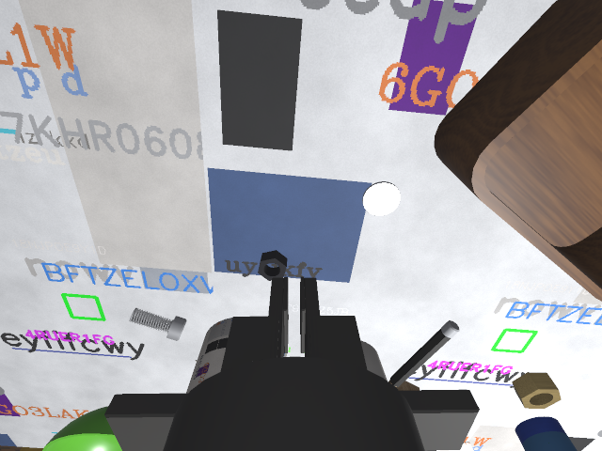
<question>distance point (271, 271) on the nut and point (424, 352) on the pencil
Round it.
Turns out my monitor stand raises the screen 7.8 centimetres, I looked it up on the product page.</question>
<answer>16 centimetres</answer>
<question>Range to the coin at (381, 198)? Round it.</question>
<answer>21 centimetres</answer>
